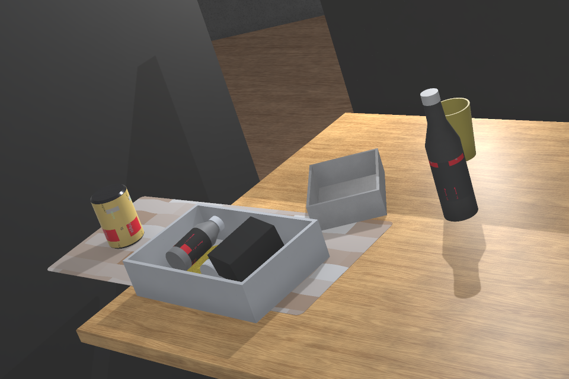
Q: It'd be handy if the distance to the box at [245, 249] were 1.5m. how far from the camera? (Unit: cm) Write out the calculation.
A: Physical size ≈ 7.6 cm
Opposite edges: (231, 233), (259, 266)
Size in pixels = √((259 − 231)² + (266 − 233)²) = 43 px
Focal length ≈ 1150 px
Distance from the camera = focal length × physical size ÷ size in pixels = 1150 × 7.6 ÷ 43 = 203.3 cm
